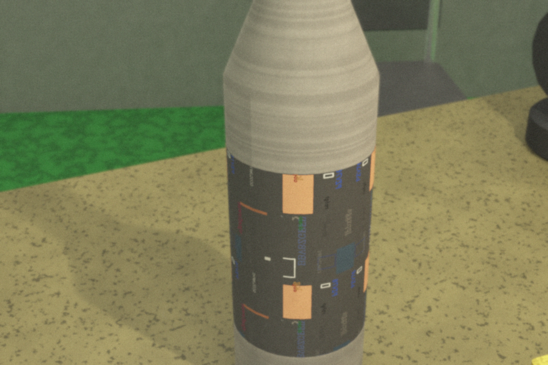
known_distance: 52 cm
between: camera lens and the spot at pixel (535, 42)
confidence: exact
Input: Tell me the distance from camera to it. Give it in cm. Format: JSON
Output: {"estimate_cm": 52}
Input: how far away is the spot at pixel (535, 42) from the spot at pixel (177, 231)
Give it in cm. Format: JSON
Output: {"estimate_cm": 27.9}
